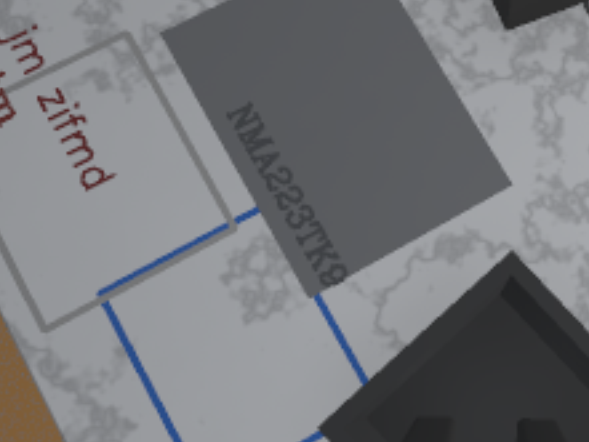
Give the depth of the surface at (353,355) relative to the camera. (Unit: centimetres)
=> approximately 29 cm
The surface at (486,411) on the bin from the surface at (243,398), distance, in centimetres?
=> approximately 10.8 cm
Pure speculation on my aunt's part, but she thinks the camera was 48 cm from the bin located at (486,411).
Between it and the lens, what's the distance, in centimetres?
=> approximately 26.7 cm
